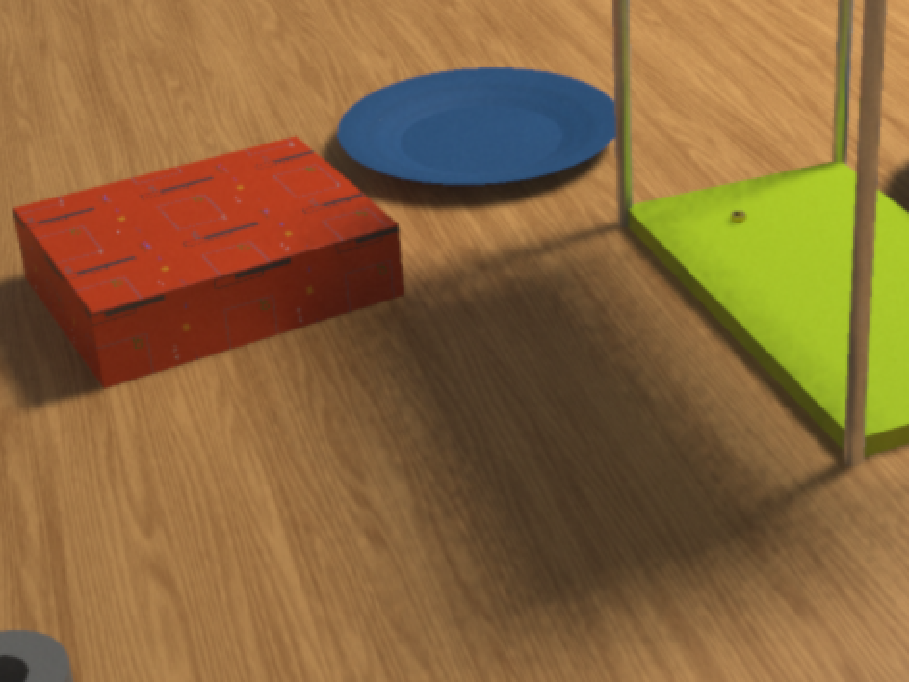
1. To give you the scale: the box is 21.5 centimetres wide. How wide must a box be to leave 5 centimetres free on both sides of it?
31.5 centimetres
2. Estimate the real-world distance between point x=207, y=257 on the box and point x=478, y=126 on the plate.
32.8 centimetres
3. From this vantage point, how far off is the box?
106.8 centimetres
